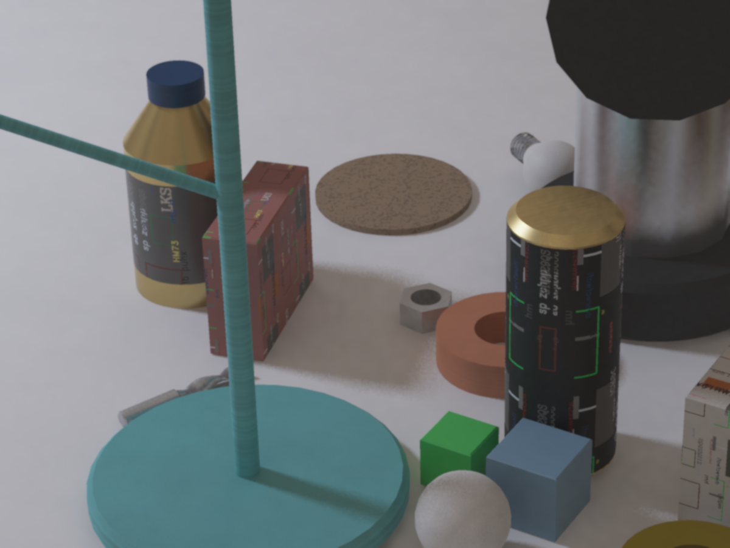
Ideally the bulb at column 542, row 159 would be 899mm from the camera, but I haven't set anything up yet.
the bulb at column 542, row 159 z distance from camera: 1233mm
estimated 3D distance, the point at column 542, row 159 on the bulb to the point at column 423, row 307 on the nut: 146mm
